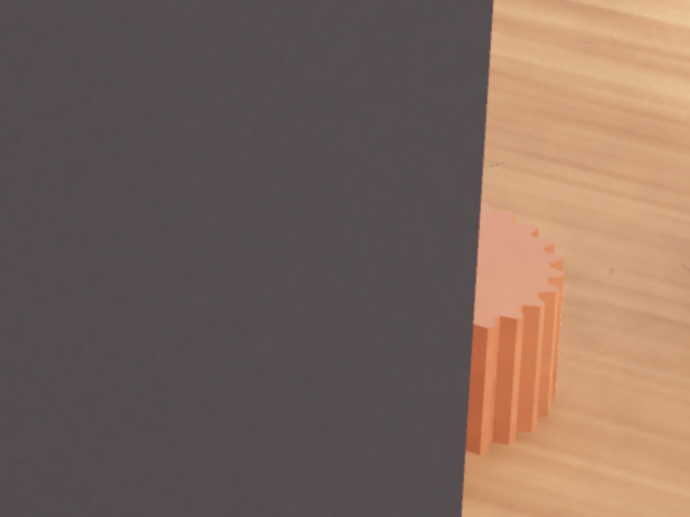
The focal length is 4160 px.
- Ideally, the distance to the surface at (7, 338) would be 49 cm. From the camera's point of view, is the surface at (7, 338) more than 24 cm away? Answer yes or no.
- Yes.
